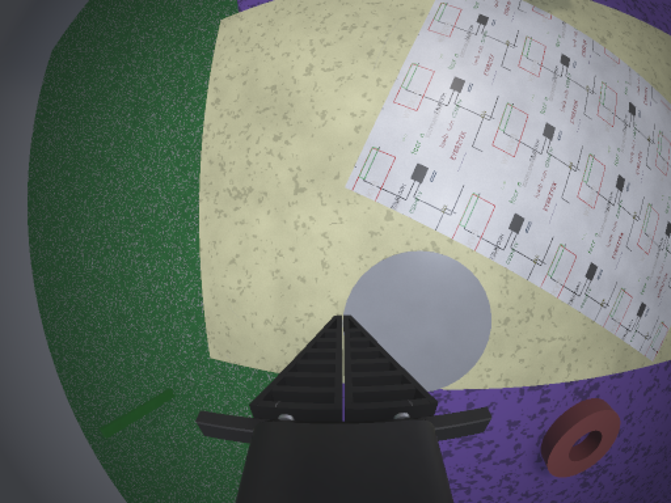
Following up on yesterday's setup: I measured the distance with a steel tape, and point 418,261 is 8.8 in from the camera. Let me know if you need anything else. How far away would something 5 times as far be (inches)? 44
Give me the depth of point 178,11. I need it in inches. 66.1
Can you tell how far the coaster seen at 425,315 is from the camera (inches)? 8.8
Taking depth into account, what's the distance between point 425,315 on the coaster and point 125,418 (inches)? 88.3
